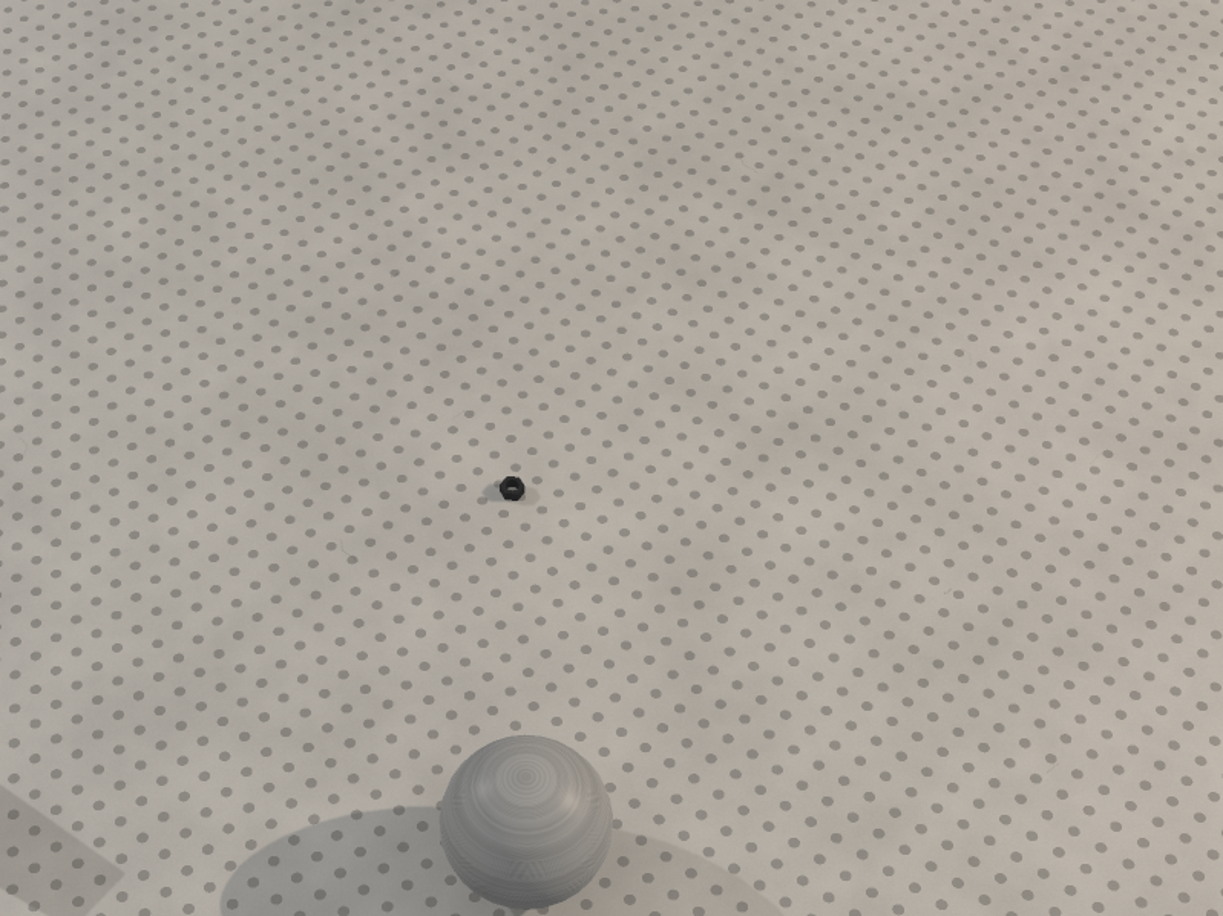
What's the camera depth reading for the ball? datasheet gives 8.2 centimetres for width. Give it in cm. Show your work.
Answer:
Physical size = 8.2 cm (given)
Opposite edges: (440, 822), (612, 822)
Size in the image = 612 − 440 = 172 px
Focal length ≈ 2170 px
Depth = focal length × physical size ÷ size in the image = 2170 × 8.2 ÷ 172 = 103.5 cm
